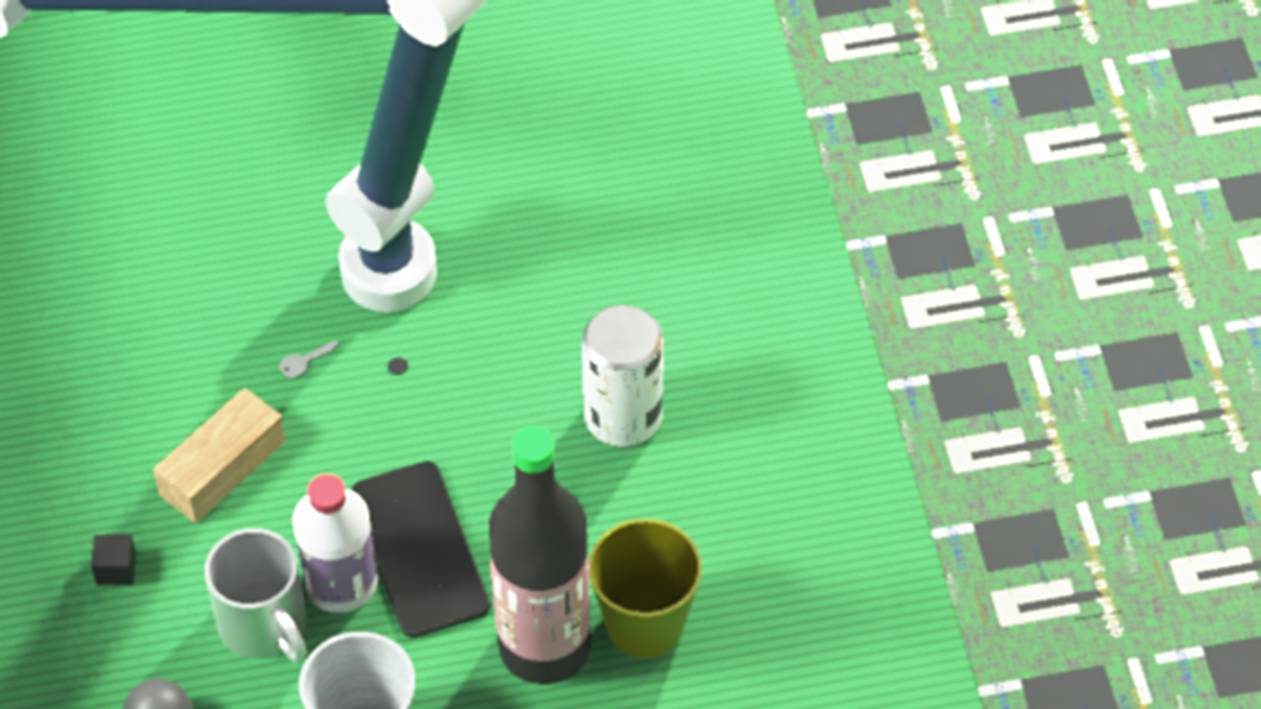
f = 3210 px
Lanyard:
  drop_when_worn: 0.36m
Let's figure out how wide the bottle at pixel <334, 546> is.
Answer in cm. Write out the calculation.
Distance from the camera ≈ 257.3 cm
Edges: (299, 548), (370, 537)
Size in pixels = √((370 - 299)² + (548 - 537)²) = 72 px
True size = distance from the camera × size in pixels / focal length = 257.3 × 72 / 3210 = 5.8 cm
